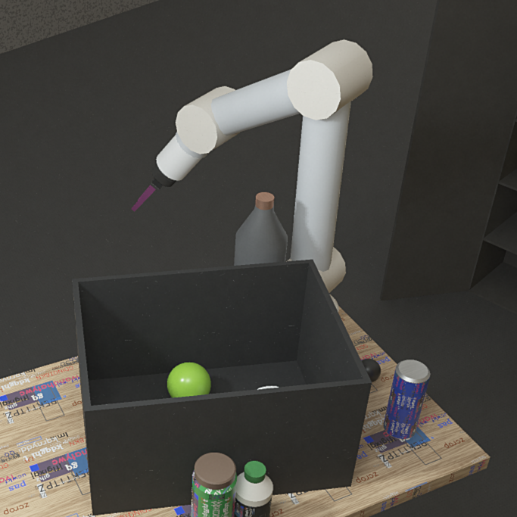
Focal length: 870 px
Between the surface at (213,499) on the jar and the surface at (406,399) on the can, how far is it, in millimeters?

378 millimetres

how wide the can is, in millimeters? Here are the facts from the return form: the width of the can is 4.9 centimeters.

49 millimetres

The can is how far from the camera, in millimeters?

1314 millimetres

